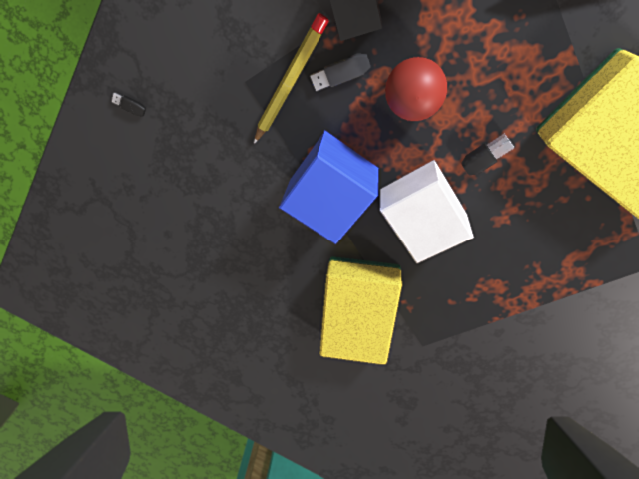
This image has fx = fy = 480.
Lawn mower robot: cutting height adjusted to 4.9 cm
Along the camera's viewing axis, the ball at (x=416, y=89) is 31.6 cm out.
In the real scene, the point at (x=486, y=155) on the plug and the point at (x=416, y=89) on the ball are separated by 8.5 cm, point to point.
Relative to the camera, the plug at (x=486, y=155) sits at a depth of 36.2 cm.
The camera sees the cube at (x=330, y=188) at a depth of 34.9 cm.
